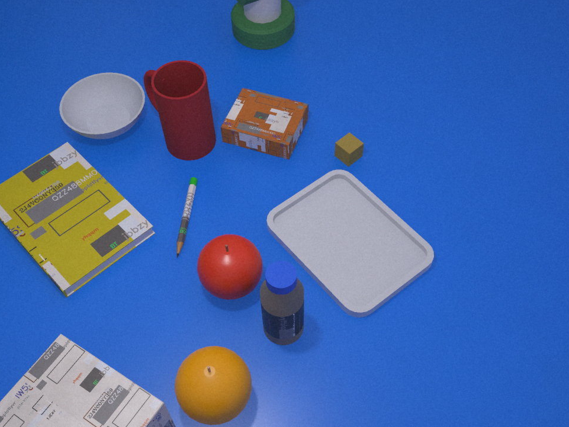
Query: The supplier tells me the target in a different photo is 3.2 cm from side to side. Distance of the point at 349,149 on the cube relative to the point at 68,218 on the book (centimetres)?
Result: approx. 35 cm
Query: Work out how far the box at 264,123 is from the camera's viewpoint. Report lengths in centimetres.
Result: approx. 86.6 cm
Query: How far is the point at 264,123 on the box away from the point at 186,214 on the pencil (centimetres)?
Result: approx. 15.8 cm
